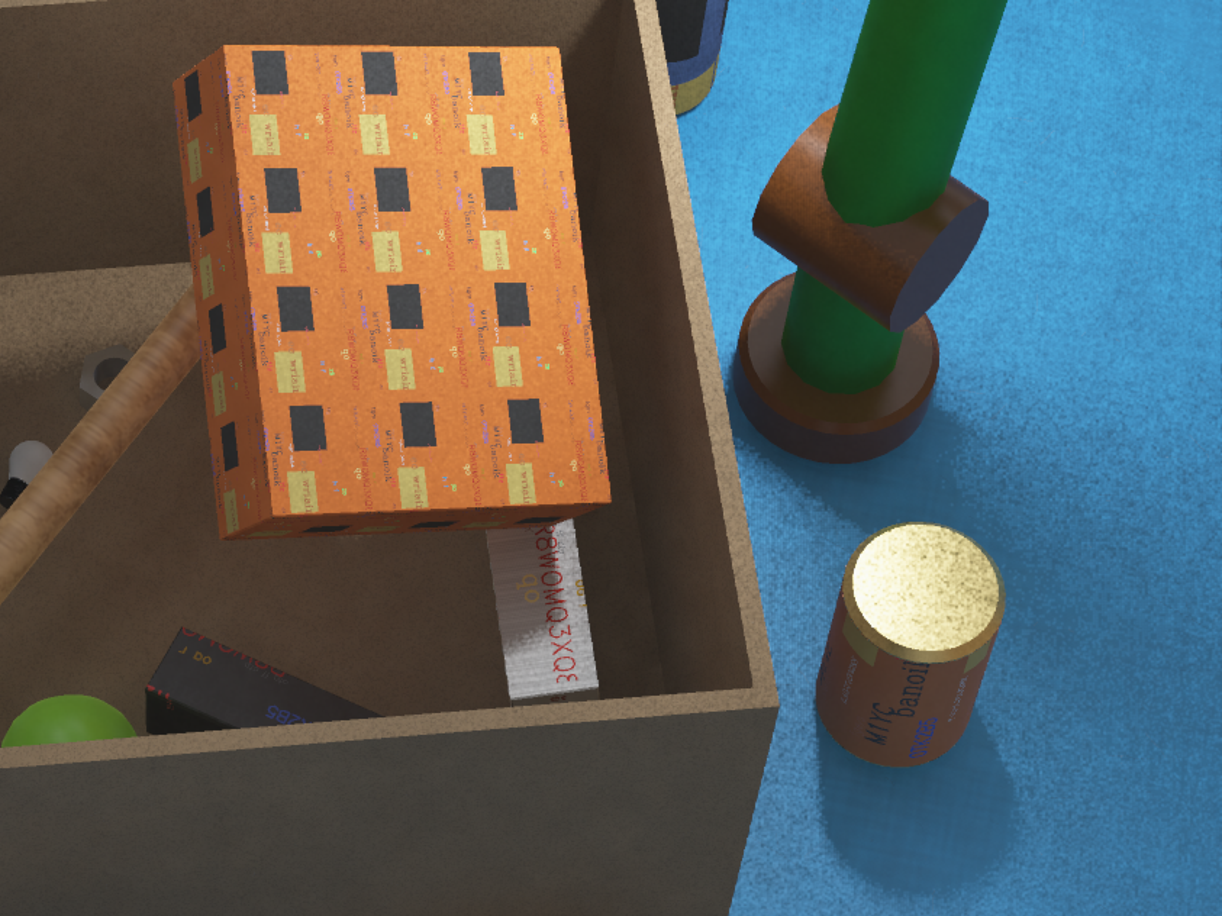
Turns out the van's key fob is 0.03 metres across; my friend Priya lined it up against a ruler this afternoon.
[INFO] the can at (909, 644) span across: 0.07 metres
